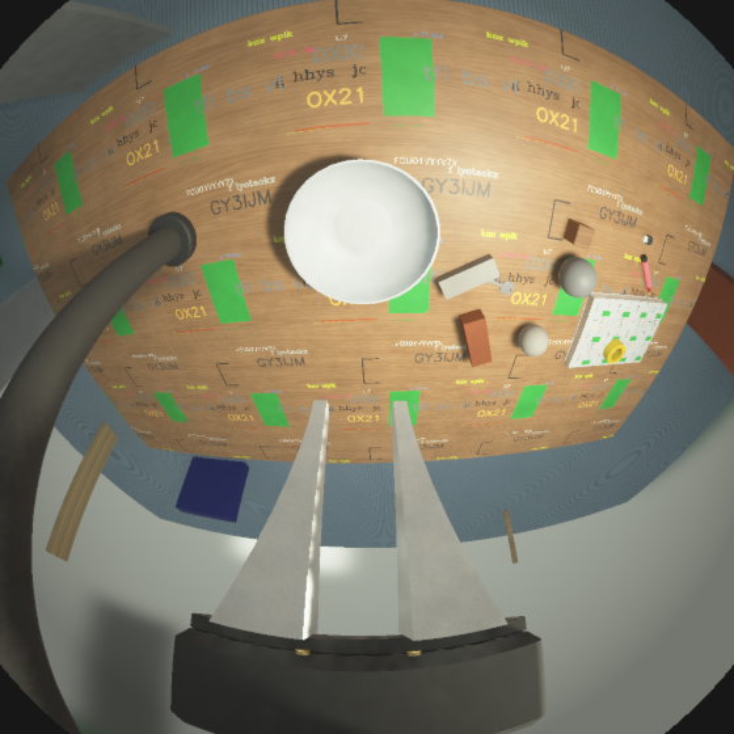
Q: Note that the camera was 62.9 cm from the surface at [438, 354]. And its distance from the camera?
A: 62.9 cm
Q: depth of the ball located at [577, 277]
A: approx. 41.4 cm
